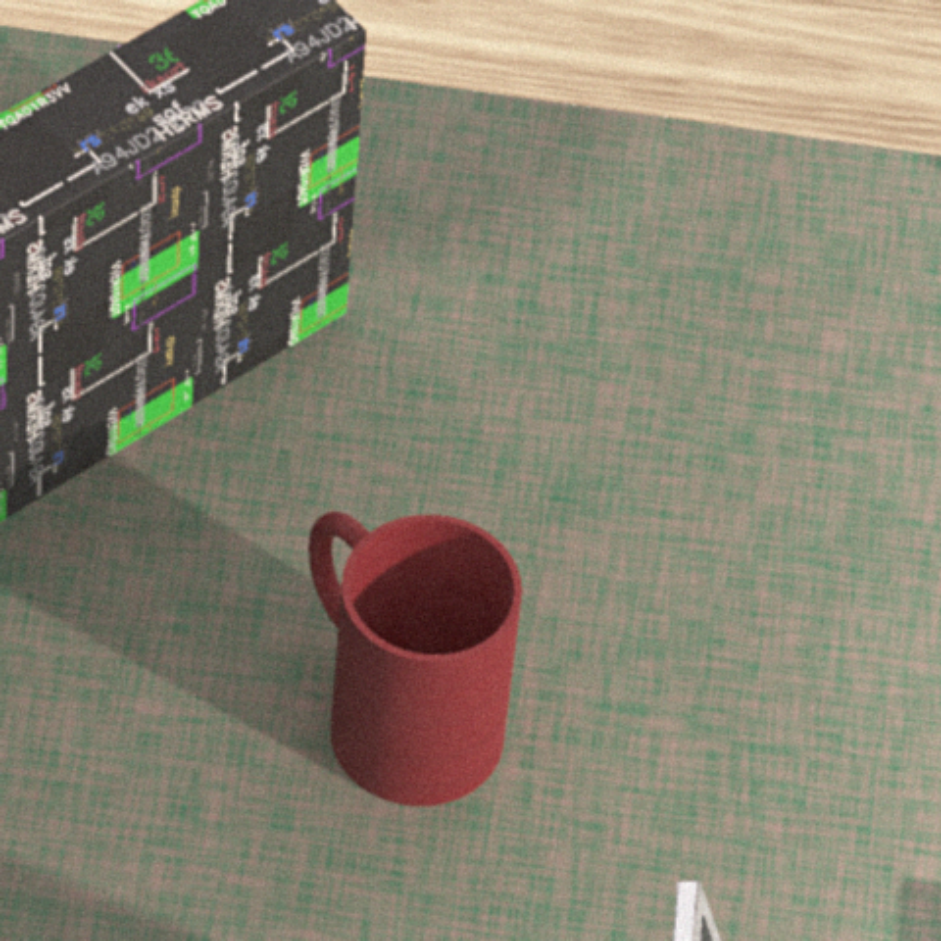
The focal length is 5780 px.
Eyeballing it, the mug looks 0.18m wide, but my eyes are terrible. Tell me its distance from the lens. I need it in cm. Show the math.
Physical size ≈ 7.0 cm
Edge pixels: (336, 659), (512, 659)
Apparent size = 512 − 336 = 176 px
Depth = focal length × physical size ÷ apparent size = 5780 × 7.0 ÷ 176 = 229.9 cm
